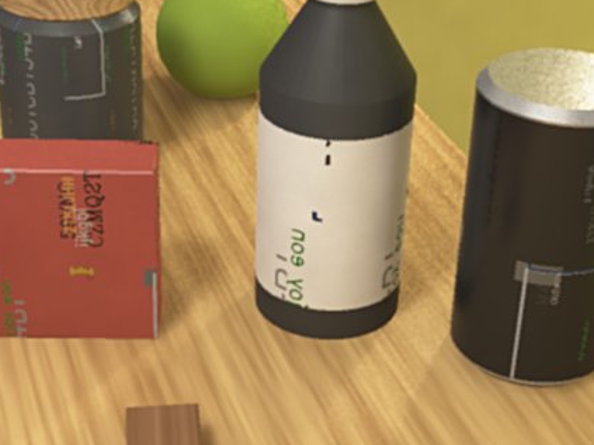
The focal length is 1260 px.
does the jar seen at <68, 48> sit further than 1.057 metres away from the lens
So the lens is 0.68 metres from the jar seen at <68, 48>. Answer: no
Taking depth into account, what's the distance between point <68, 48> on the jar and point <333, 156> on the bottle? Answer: 0.187 metres
